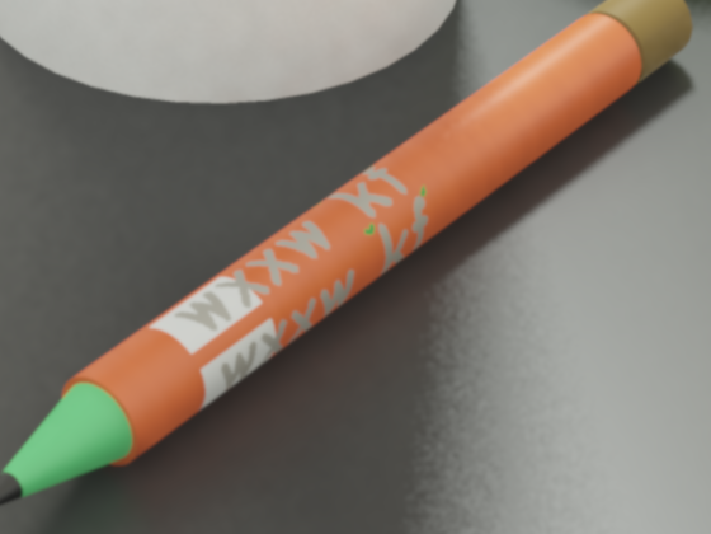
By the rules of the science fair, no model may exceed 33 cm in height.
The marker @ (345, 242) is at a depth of 41 cm.
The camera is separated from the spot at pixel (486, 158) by 43 cm.
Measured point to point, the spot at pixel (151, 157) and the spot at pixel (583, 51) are 6 cm apart.
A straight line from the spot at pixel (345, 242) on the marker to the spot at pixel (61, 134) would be 6 cm long.
